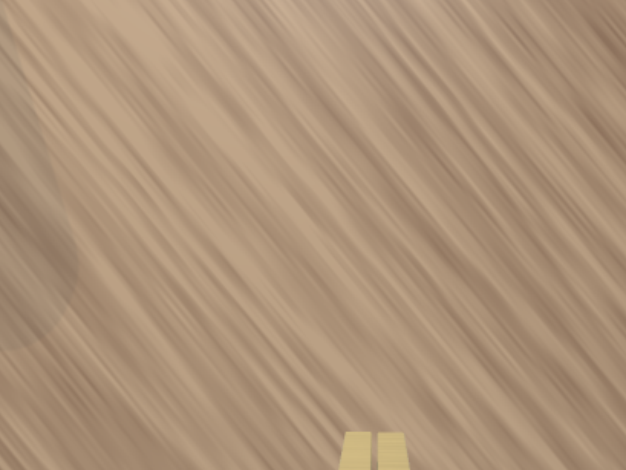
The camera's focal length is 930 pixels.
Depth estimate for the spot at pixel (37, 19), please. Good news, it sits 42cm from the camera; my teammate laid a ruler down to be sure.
42cm

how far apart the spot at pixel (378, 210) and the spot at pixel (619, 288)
~11.2cm

